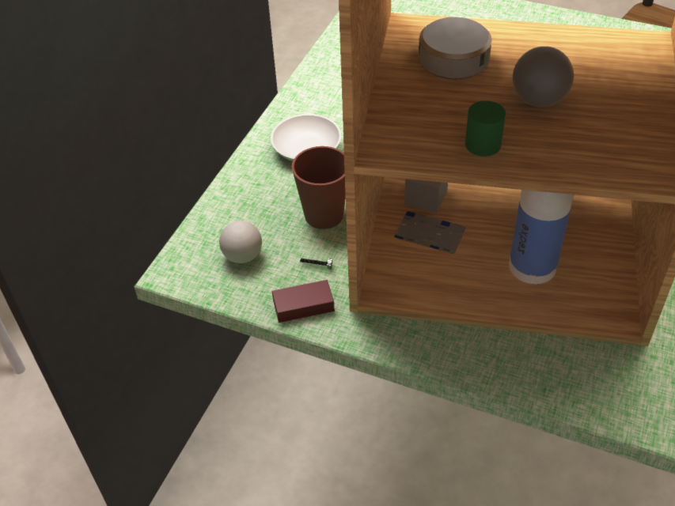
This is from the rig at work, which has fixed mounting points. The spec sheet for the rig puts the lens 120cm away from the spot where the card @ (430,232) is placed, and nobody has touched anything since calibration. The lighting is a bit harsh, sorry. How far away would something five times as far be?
600cm
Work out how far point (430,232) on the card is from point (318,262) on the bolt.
16.1cm
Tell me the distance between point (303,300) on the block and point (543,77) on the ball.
40.2cm
